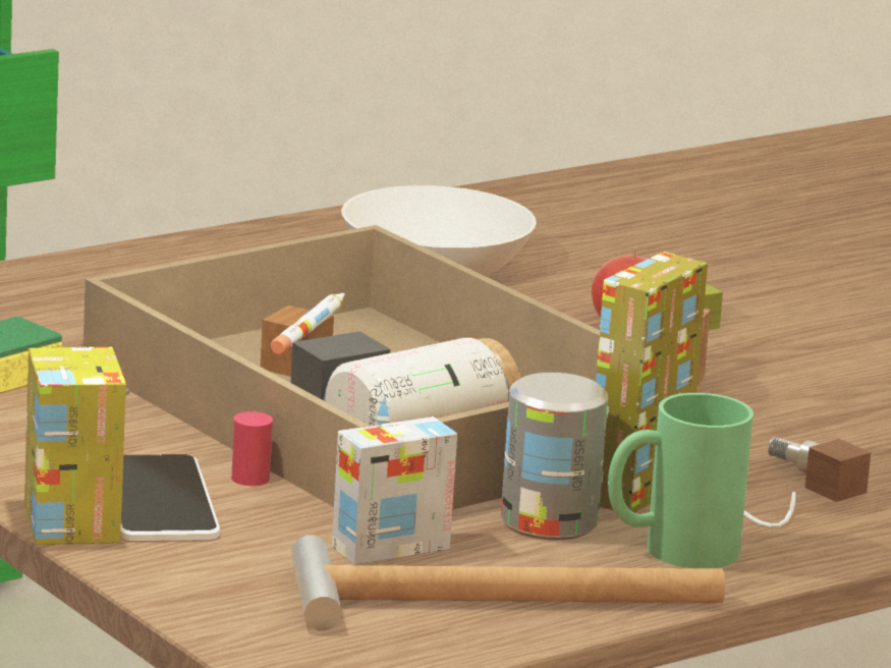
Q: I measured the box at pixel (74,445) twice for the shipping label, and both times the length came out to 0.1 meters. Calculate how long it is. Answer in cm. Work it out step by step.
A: Actual size = 10.0 cm (from the question)
No estimate is needed, so the answer is 10.0 cm.
